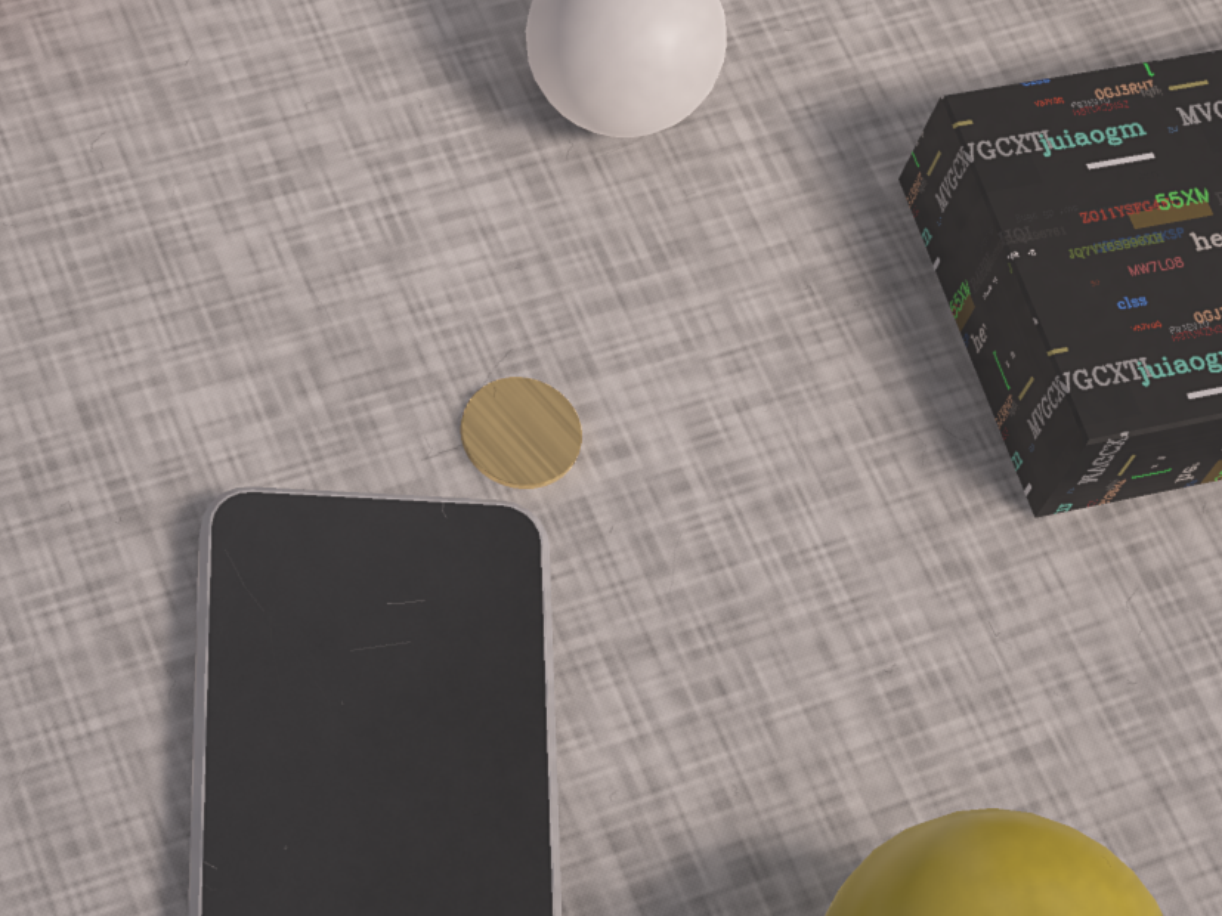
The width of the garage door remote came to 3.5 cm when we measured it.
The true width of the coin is 2.5 cm.
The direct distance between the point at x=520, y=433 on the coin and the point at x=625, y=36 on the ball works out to 8.5 cm.
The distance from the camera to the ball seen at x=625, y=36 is 65.3 cm.
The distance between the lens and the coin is 64.5 cm.
